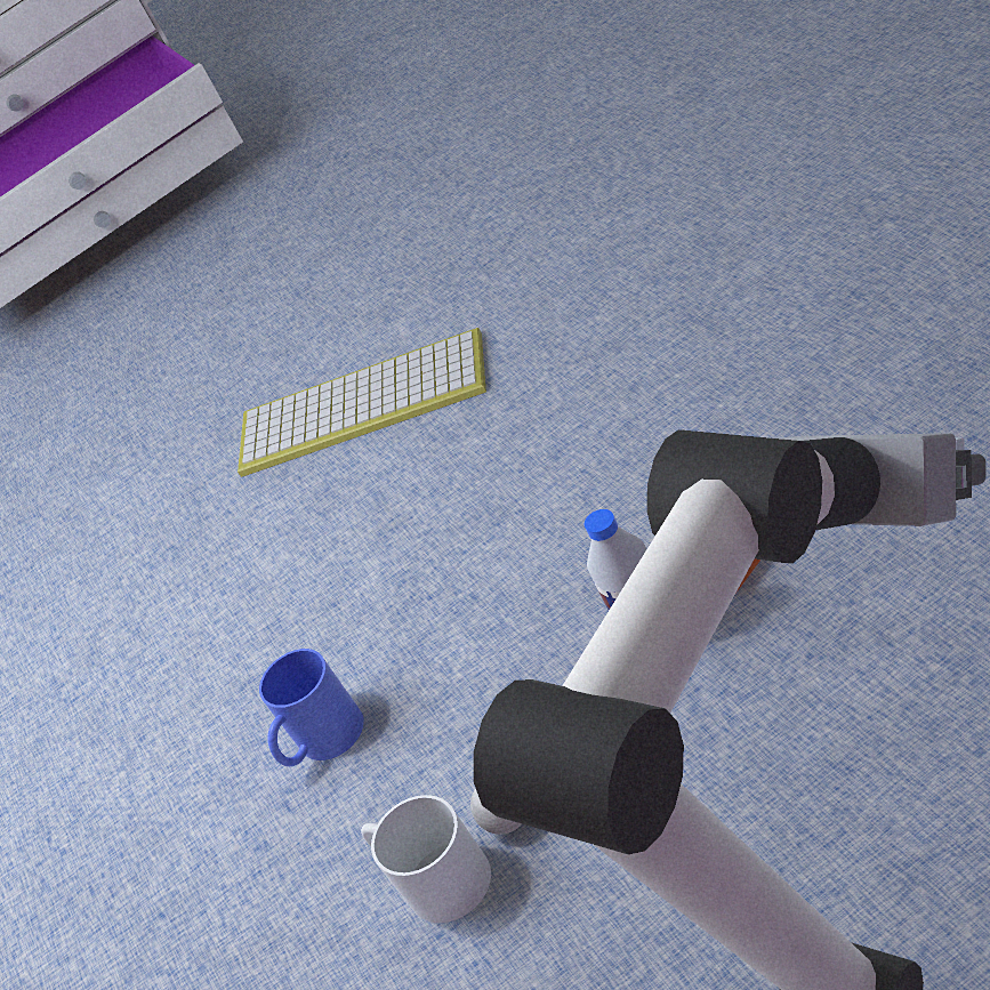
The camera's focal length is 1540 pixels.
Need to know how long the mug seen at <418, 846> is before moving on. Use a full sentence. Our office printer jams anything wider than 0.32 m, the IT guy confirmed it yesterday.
The overall length of the mug seen at <418, 846> works out to 0.12 m.
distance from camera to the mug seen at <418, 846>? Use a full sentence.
The camera sees the mug seen at <418, 846> at a depth of 1.52 m.
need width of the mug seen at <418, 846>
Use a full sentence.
Edge to edge, the mug seen at <418, 846> spans 0.08 m.
